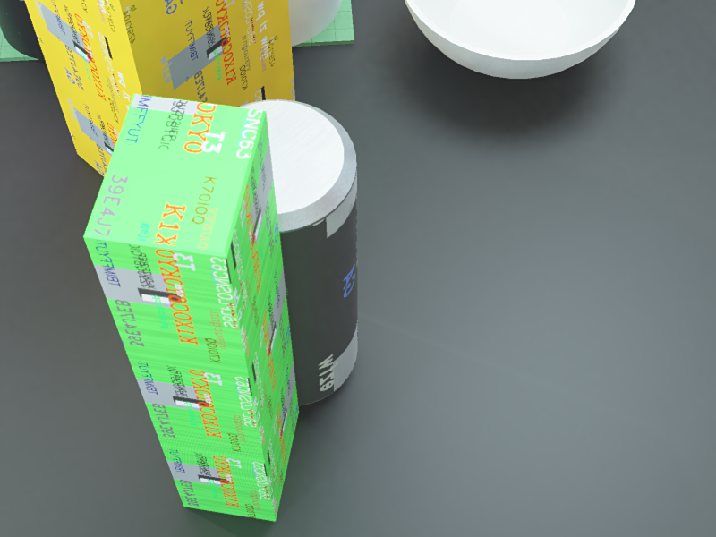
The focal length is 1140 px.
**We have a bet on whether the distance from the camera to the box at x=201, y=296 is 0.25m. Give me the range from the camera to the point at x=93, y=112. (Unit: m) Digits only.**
0.475

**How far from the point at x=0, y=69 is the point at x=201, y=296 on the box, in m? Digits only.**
0.313

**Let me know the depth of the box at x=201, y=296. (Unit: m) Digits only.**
0.296

